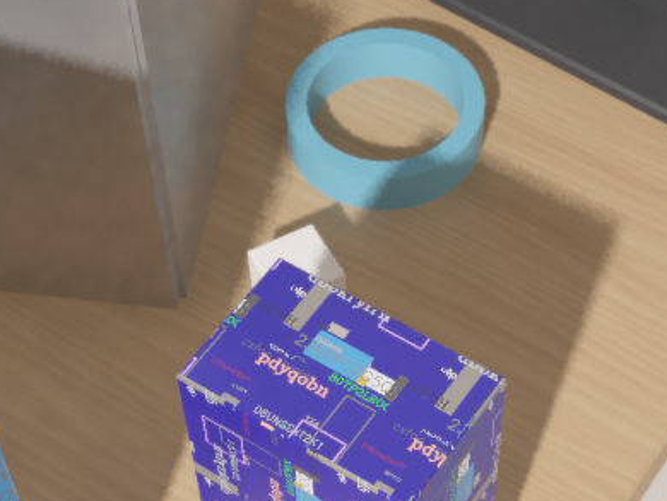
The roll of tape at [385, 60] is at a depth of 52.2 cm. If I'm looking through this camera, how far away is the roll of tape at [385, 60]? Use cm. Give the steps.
Distance from the camera ≈ 52.2 cm, as given
There's nothing to calculate: the depth is 52.2 cm.
